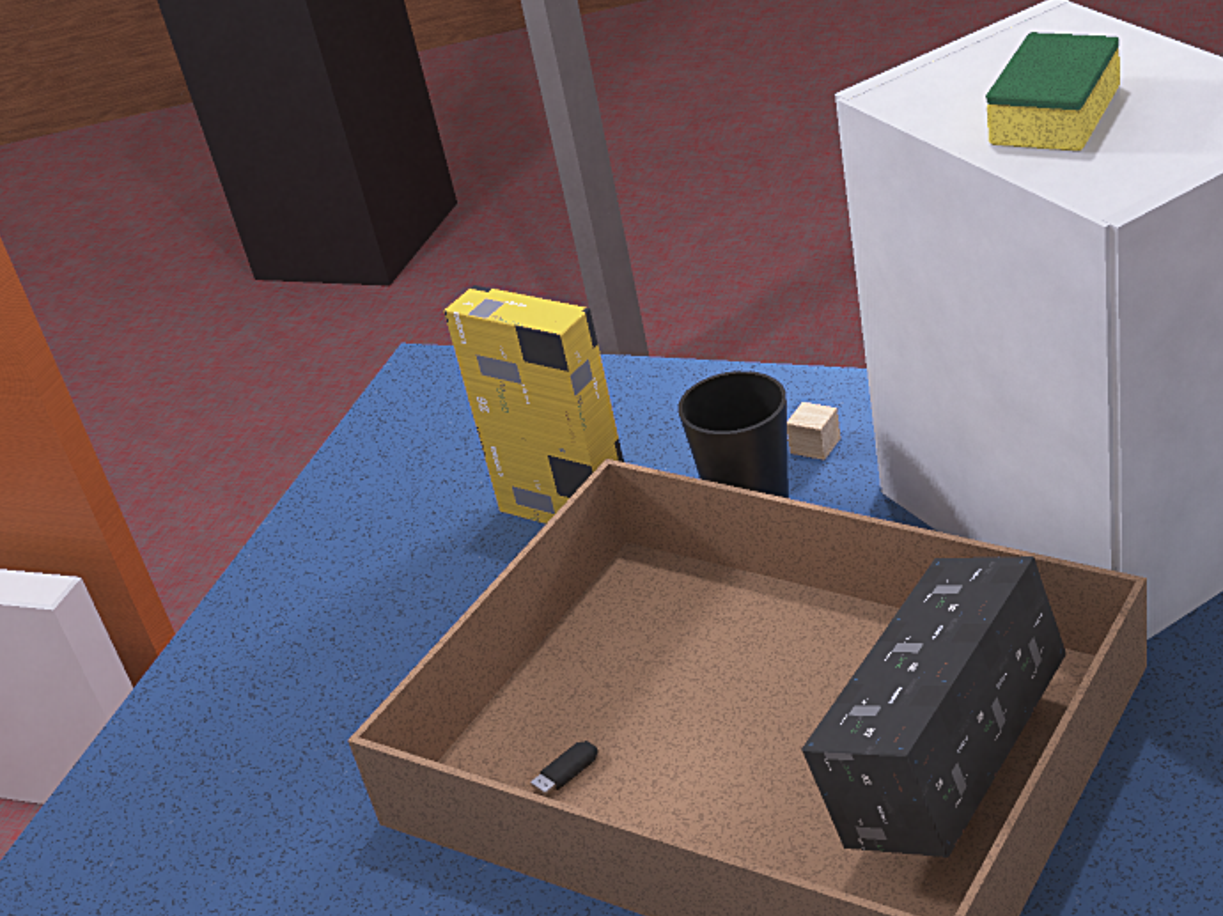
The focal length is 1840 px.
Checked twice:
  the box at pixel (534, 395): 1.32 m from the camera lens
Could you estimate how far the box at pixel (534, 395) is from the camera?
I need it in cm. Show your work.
Distance from the camera ≈ 132.0 cm (given)
No estimate is needed, so the answer is 132.0 cm.
